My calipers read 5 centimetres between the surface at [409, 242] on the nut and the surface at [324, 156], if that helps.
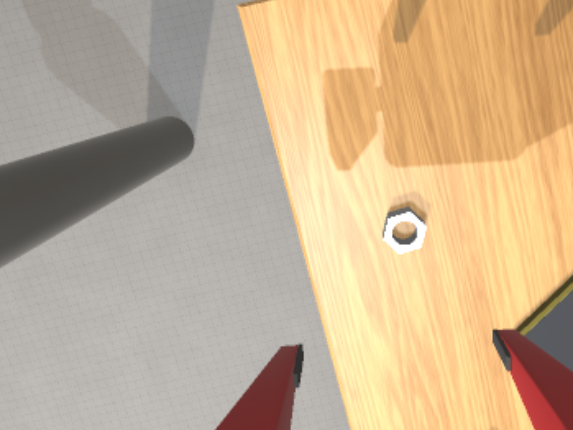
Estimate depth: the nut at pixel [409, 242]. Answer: 22 centimetres
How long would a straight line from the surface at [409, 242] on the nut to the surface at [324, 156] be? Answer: 5 centimetres
